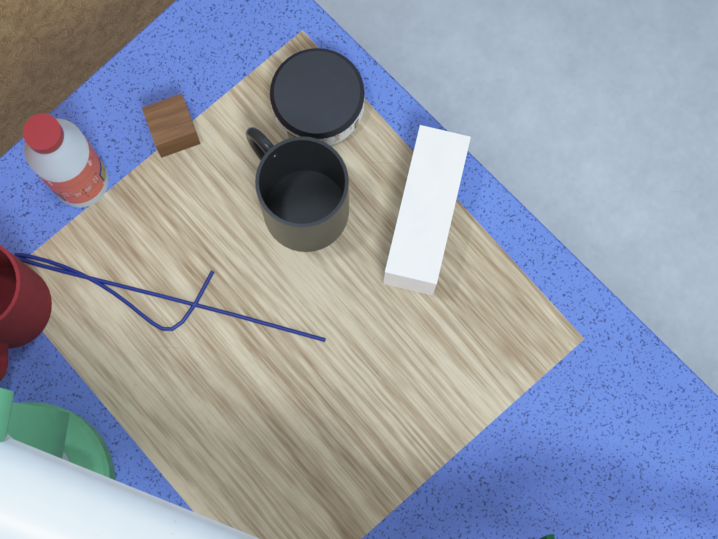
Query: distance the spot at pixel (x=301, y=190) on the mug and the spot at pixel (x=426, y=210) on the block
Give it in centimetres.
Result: about 12.7 centimeters
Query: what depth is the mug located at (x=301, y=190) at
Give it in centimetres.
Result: about 119 centimeters
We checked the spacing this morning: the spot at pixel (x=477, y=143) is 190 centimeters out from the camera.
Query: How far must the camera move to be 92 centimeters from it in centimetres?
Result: 98 centimeters
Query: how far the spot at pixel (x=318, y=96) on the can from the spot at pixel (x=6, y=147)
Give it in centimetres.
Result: about 57.9 centimeters
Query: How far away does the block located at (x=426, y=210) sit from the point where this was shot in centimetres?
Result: about 115.2 centimeters
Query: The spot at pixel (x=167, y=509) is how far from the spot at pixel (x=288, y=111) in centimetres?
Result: about 45.3 centimeters
